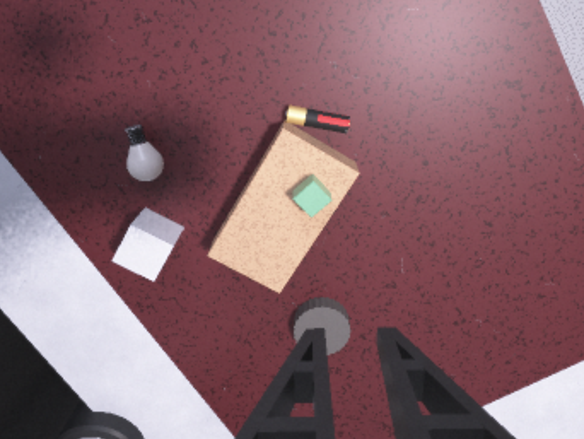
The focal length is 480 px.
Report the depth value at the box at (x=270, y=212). 38.4 centimetres
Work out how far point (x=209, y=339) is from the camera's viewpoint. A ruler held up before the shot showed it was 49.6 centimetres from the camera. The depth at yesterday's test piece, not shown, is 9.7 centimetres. 49.6 centimetres
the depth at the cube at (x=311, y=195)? 37.3 centimetres
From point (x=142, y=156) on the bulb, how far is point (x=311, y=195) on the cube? 14.4 centimetres
